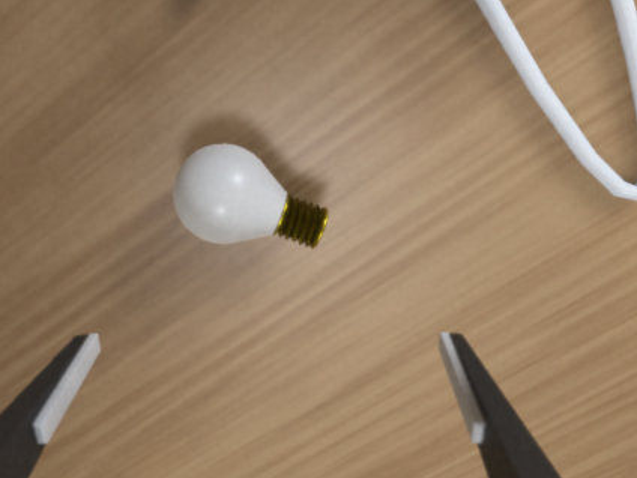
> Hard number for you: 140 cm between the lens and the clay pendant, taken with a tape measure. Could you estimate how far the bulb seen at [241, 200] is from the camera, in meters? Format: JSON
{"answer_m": 0.201}
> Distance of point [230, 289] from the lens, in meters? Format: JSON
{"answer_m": 0.254}
